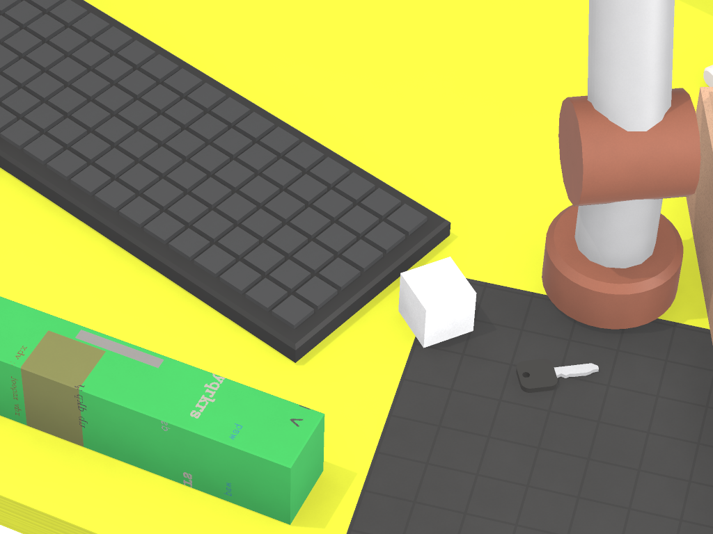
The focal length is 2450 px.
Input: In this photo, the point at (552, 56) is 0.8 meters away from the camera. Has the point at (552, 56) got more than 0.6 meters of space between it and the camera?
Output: Yes.
